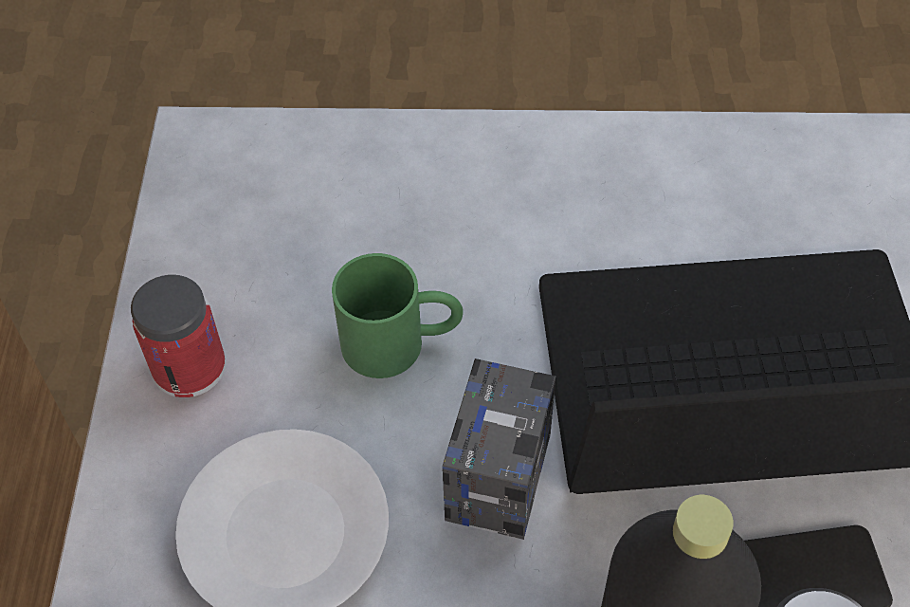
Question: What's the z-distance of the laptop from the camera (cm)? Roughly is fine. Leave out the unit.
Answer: 109

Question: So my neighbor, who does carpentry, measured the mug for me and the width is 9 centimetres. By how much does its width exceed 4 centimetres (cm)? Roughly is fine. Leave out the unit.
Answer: 5

